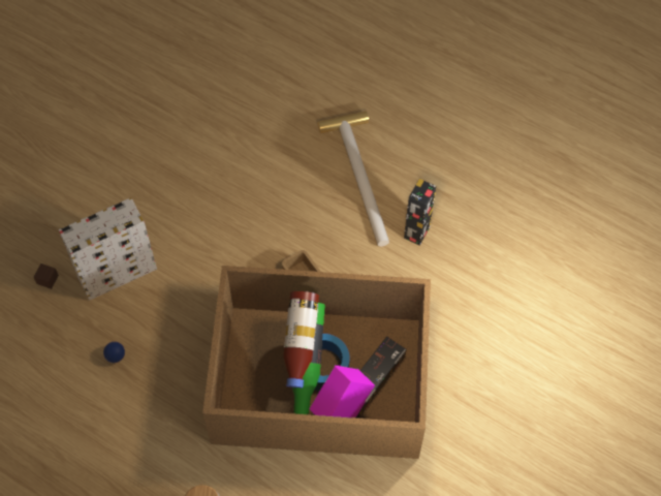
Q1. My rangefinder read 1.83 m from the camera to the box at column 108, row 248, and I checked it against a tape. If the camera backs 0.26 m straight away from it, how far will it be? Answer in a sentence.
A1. Going by the figure you gave, it's 2.09 m.

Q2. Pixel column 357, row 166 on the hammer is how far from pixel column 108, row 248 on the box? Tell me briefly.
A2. Straight line: 0.46 m.

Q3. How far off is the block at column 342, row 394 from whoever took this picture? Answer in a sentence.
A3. That's 1.73 m.

